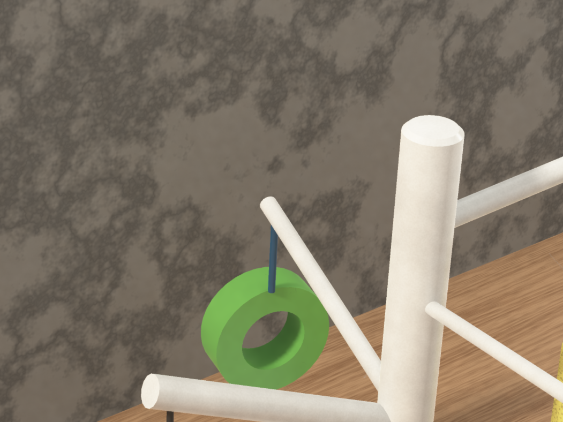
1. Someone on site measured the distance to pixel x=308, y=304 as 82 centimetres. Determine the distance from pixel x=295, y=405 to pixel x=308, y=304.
about 15.4 centimetres
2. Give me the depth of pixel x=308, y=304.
82 centimetres
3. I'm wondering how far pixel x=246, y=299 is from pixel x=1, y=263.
about 13 centimetres
